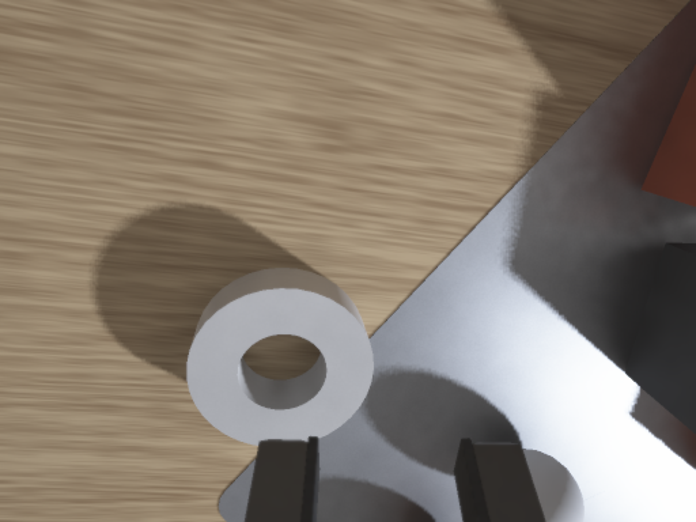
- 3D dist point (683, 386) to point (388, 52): 17 centimeters
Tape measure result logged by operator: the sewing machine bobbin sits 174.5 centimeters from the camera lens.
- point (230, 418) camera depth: 17.9 centimeters
